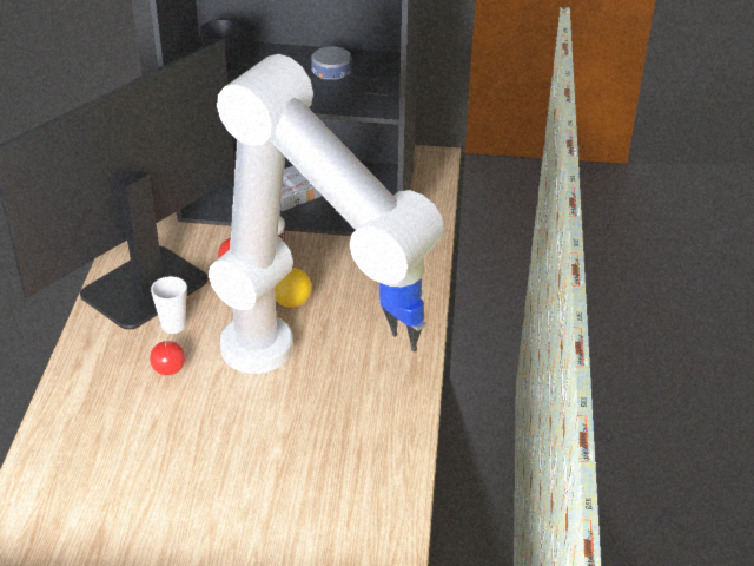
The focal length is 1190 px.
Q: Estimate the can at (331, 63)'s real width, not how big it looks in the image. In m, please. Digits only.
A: 0.08
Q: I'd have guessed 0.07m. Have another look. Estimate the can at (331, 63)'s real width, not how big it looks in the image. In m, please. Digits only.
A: 0.08
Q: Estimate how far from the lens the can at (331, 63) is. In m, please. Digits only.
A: 2.44
